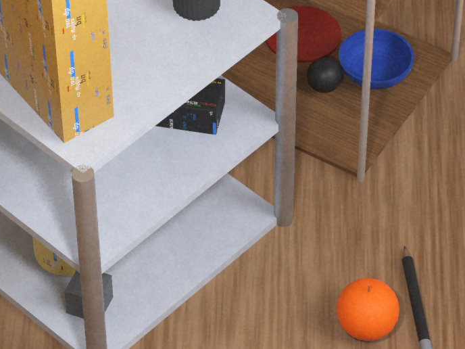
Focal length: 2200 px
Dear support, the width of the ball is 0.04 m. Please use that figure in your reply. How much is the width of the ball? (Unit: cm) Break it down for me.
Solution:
Real size = 4.0 cm (as stated)
There's nothing to calculate: the width is 4.0 cm.
